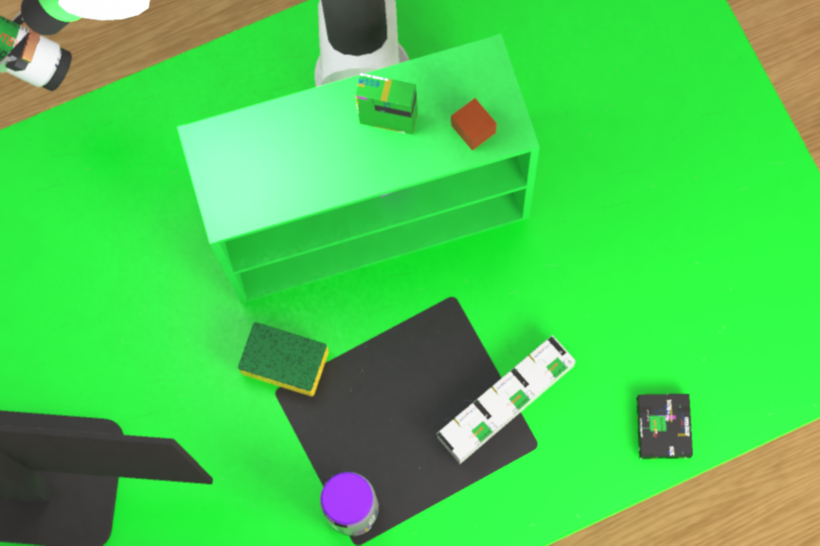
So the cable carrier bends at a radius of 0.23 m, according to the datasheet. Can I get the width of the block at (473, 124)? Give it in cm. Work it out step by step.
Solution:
Distance from the camera ~ 204.0 cm
Opposite edges: (459, 135), (487, 113)
Span in the image = sqrt((487 - 459)**2 + (135 - 113)**2) = 36 px
Focal length ~ 1730 px
Physical span = distance from the camera * span in the image / focal length = 204.0 * 36 / 1730 = 4.2 cm
